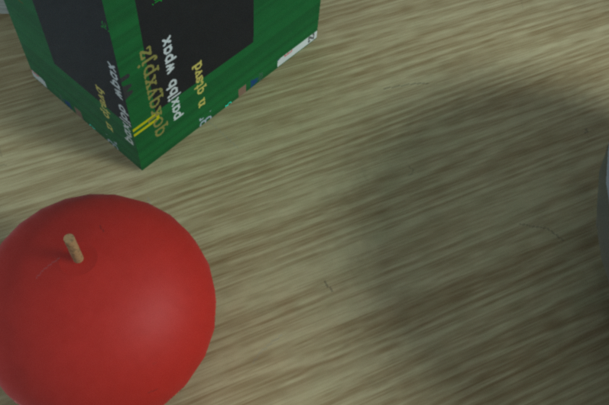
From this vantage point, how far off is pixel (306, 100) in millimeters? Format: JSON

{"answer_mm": 269}

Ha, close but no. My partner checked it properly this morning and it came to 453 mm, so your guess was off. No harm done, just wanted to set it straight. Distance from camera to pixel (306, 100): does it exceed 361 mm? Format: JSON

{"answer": true}

